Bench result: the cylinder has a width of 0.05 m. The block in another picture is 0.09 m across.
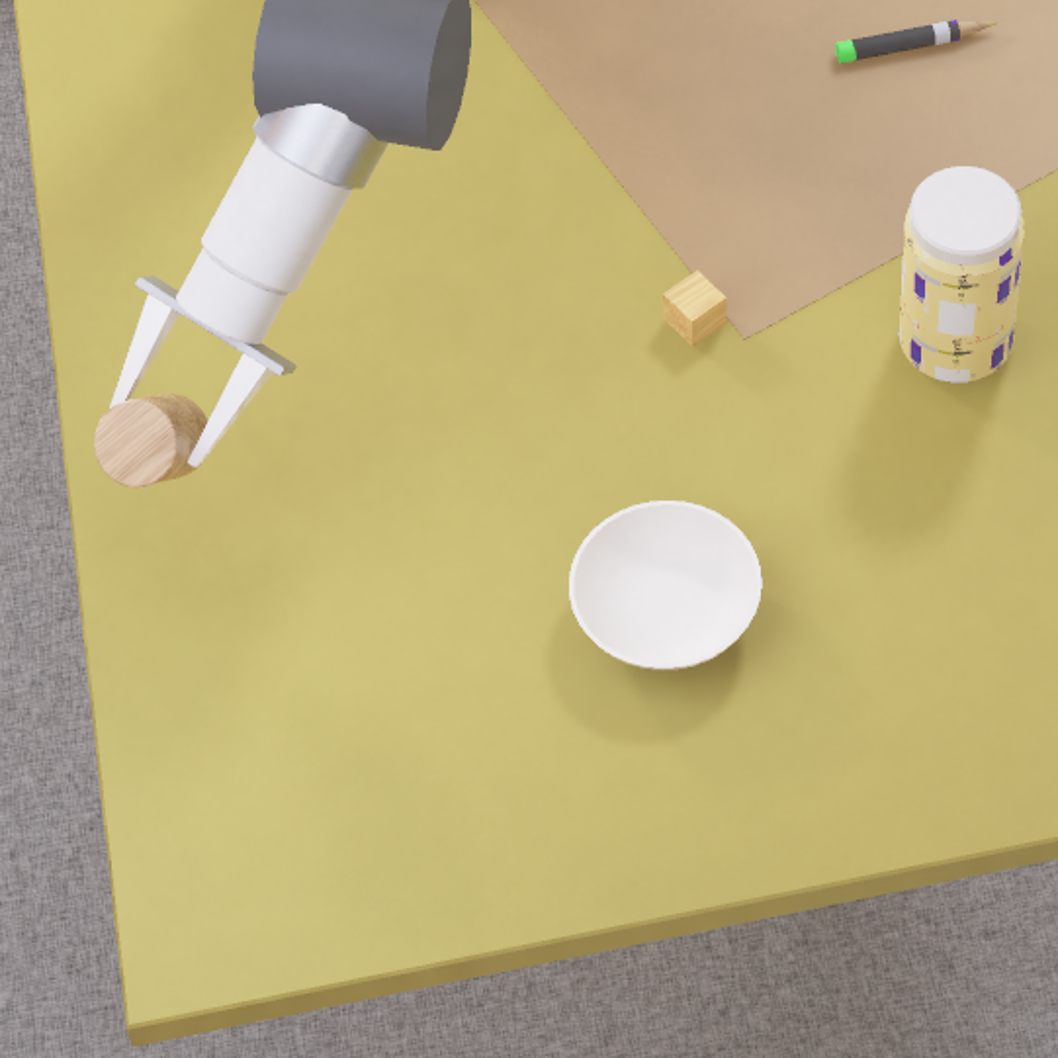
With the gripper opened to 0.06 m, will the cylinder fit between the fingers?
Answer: Yes
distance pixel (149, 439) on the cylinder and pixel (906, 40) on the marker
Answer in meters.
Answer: 0.49 m
